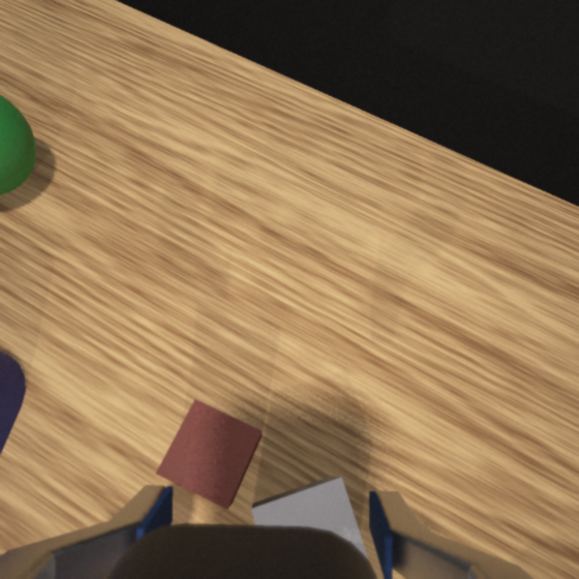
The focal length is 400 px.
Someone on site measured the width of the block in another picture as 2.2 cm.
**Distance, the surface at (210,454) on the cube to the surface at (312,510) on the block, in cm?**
4.4

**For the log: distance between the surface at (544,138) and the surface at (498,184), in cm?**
34.1

